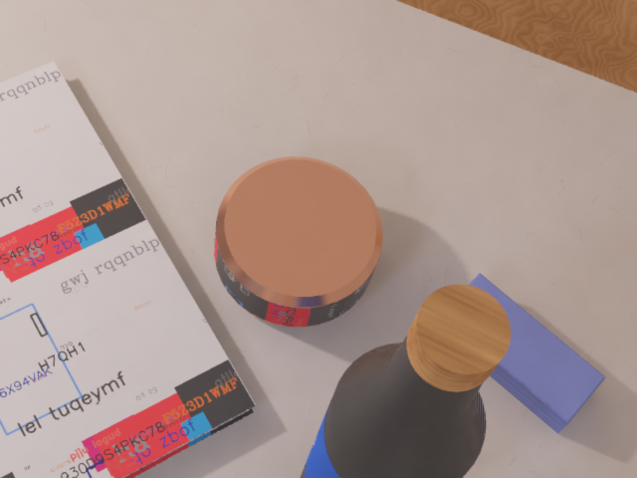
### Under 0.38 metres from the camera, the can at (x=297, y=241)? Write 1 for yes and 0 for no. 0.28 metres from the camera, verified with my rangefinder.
1

